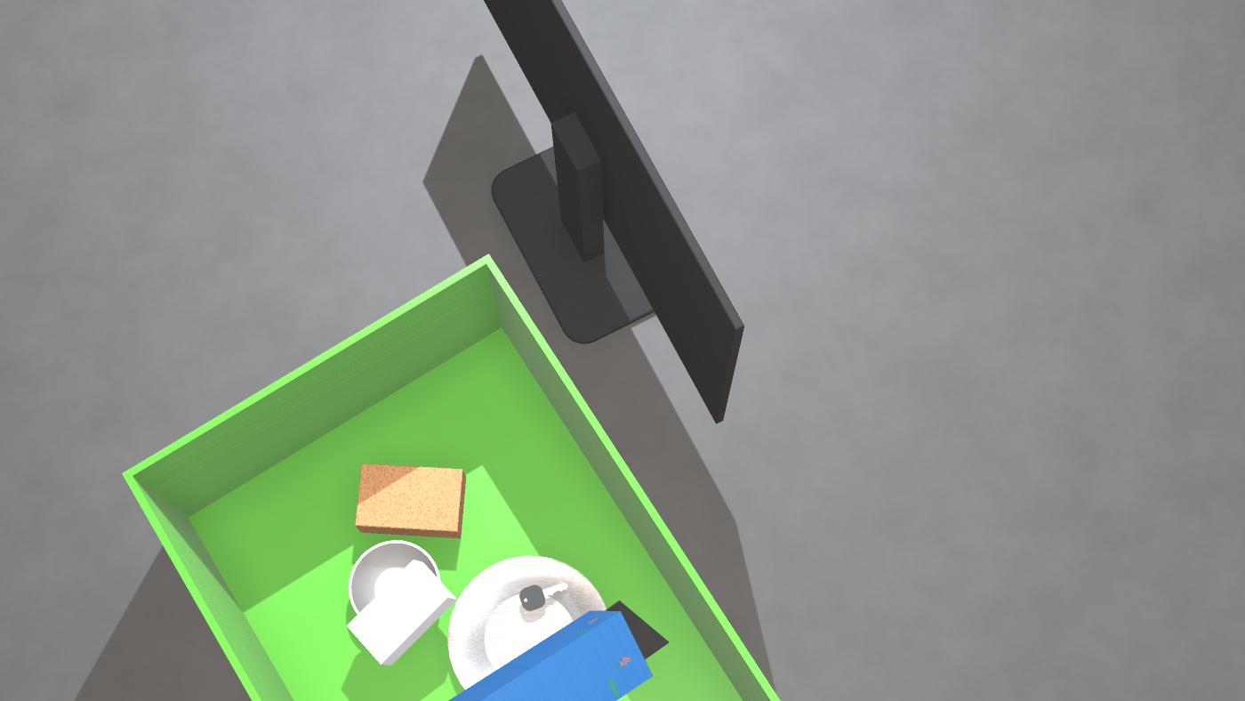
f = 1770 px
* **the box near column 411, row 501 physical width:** 0.07 metres
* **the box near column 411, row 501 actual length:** 0.11 metres
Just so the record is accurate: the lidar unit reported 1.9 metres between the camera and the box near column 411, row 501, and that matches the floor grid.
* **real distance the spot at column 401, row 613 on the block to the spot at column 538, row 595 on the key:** 0.15 metres
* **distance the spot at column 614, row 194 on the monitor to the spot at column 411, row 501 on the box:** 0.41 metres
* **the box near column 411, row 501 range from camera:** 1.9 metres
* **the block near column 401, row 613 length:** 0.1 metres
